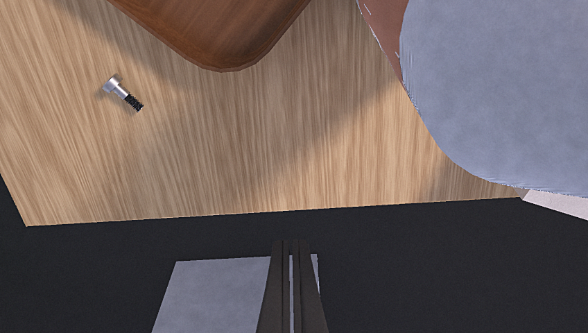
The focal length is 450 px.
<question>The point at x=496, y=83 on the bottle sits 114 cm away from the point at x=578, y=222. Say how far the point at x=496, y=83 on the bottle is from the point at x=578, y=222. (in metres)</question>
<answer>I get 1.14 m.</answer>
